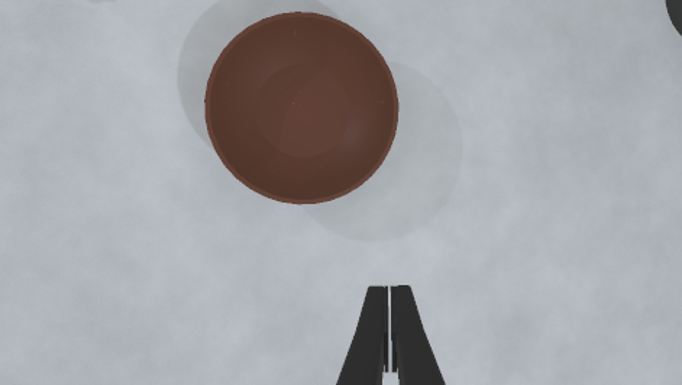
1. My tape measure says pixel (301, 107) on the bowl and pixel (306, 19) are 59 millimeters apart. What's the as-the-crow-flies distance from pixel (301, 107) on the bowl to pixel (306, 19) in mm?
59 millimeters
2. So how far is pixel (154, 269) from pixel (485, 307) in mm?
~237 millimeters
